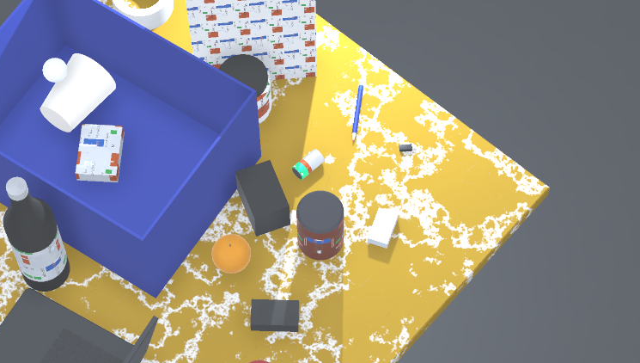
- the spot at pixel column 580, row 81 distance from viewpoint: 3.93 metres.
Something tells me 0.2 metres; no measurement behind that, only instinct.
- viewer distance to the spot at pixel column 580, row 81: 3.93 metres.
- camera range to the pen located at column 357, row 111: 2.95 metres.
